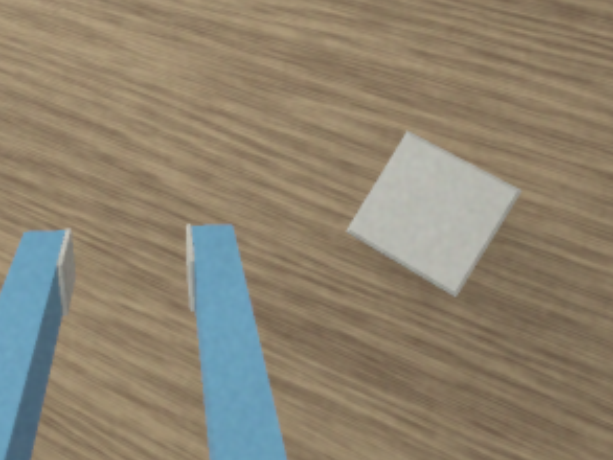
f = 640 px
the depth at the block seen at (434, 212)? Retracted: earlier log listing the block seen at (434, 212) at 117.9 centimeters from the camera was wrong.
The block seen at (434, 212) is at a depth of 19.1 centimeters.

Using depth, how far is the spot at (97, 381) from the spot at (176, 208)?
A straight line from the spot at (97, 381) to the spot at (176, 208) would be 7.5 centimeters long.

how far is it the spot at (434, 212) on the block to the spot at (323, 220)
The segment joining the spot at (434, 212) on the block and the spot at (323, 220) has a length of 5.8 centimeters.

